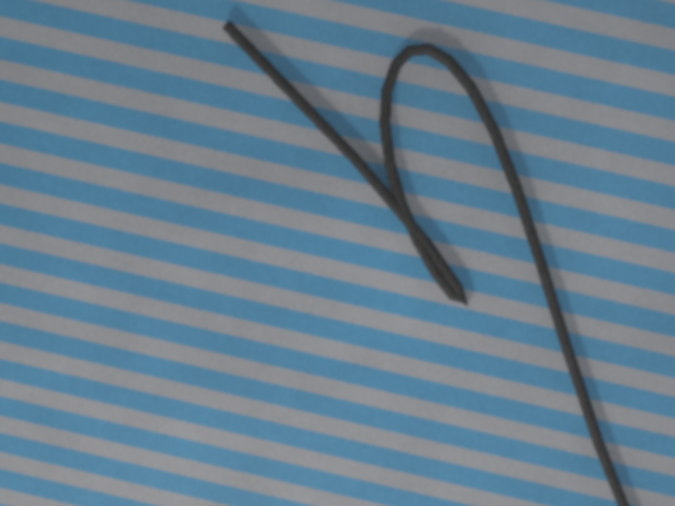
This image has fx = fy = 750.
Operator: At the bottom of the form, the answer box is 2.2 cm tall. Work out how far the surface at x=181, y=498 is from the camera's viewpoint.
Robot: 22.7 cm
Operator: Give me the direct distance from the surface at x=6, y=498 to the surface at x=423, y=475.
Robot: 13 cm
